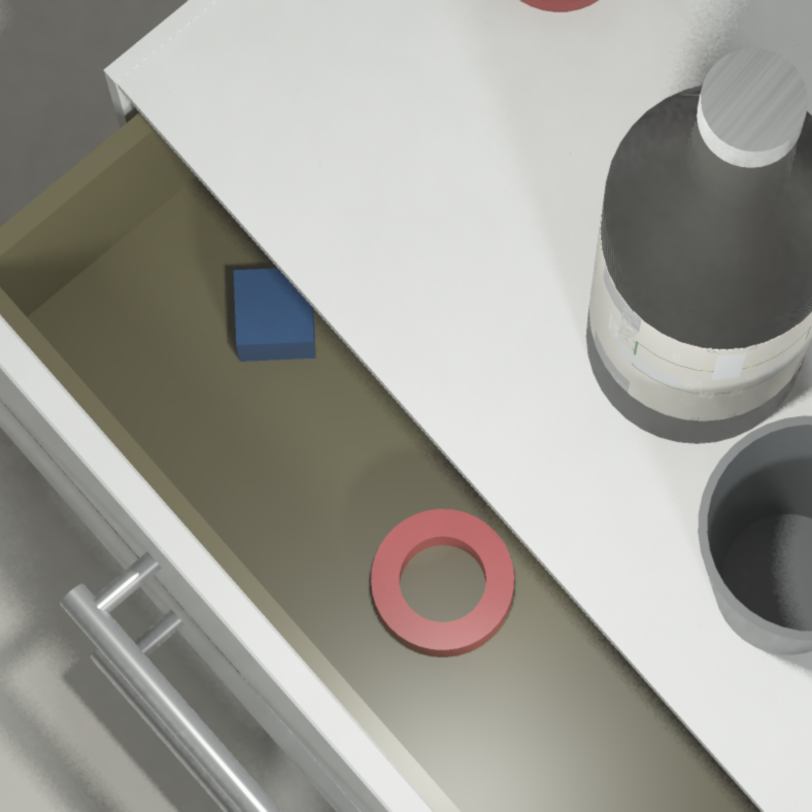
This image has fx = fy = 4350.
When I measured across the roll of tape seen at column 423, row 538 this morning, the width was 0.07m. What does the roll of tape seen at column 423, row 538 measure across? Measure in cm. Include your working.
Physical size ≈ 7.0 cm (given)
So the width is 7.0 cm.
